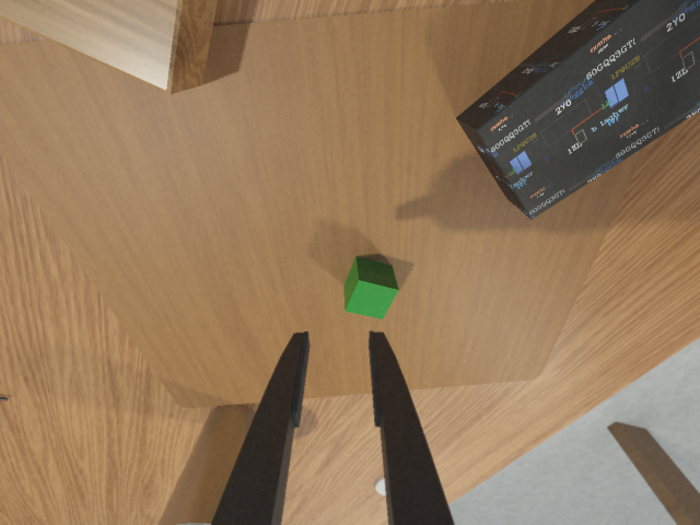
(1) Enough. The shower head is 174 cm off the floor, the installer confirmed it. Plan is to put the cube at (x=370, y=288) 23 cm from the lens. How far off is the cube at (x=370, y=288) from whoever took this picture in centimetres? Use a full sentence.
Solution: The cube at (x=370, y=288) sits 22.2cm from the camera.
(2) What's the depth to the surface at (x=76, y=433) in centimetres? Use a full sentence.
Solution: The range from the camera to the surface at (x=76, y=433) is 37cm.
